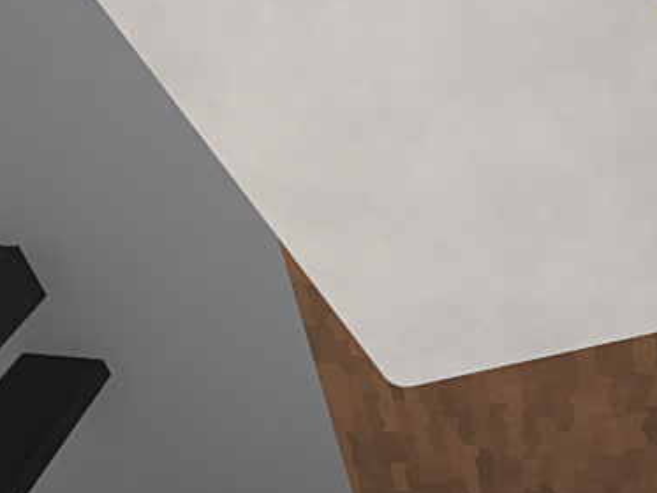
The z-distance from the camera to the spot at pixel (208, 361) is 161.8 centimeters.
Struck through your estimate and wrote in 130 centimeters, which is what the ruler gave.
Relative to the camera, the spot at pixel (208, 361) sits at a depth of 130 centimeters.
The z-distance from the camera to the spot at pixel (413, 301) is 36.6 centimeters.
